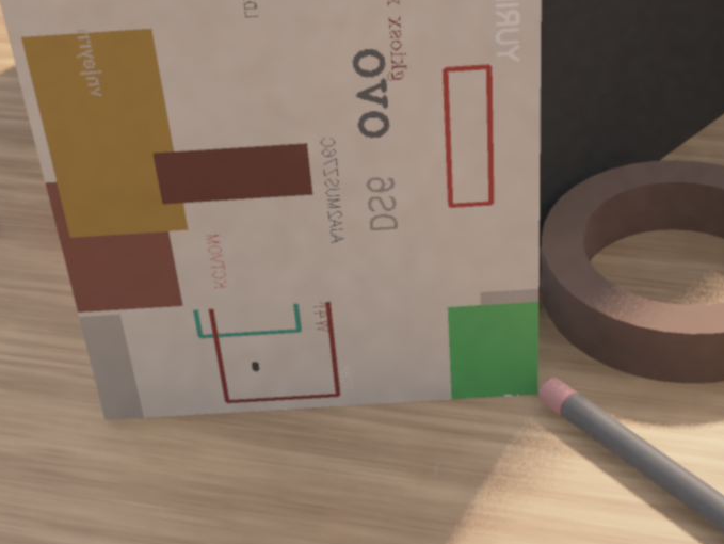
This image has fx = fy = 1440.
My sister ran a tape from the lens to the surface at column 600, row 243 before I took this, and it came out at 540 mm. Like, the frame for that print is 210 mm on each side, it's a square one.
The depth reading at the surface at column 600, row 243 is 540 mm.
